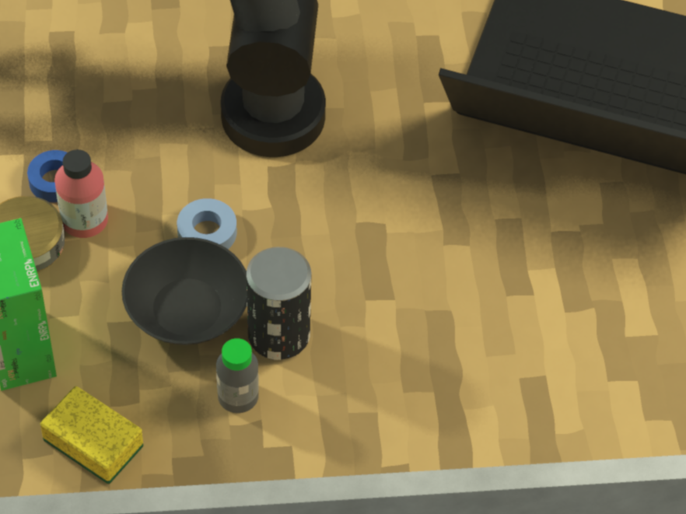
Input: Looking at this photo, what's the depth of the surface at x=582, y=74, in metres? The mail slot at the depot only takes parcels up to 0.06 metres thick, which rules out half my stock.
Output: 2.38 metres.
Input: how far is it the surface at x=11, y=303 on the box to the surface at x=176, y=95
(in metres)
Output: 0.44 metres.
